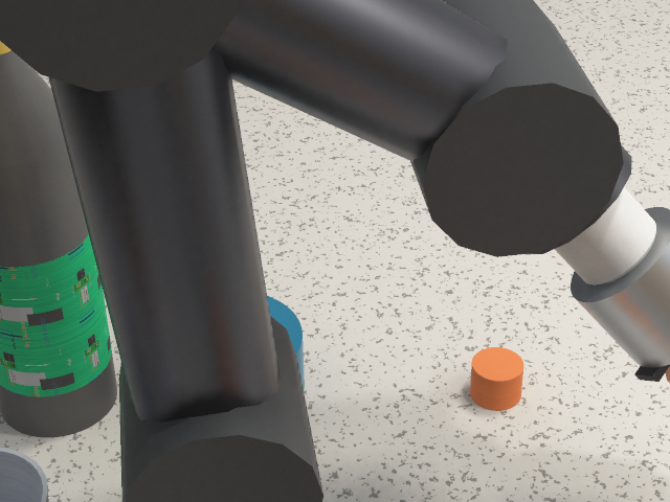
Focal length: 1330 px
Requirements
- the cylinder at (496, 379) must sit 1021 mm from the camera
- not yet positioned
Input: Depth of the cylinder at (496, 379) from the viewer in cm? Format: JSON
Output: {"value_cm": 96.5}
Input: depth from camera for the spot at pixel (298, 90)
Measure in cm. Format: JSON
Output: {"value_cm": 64.3}
